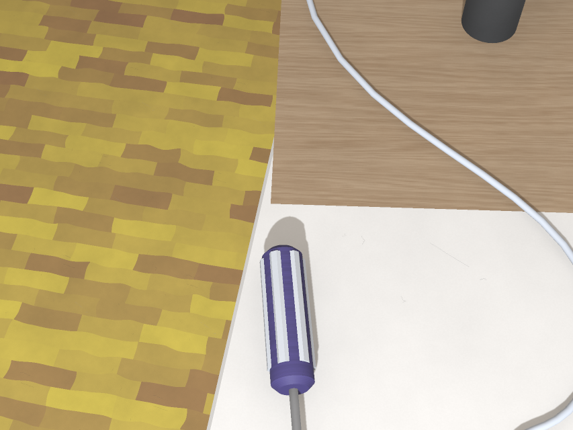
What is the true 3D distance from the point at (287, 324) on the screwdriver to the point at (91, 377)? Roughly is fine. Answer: ~84 centimeters
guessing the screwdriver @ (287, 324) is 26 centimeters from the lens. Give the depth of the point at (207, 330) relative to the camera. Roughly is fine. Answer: ~121 centimeters
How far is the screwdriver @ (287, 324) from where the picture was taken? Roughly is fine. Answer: ~40 centimeters
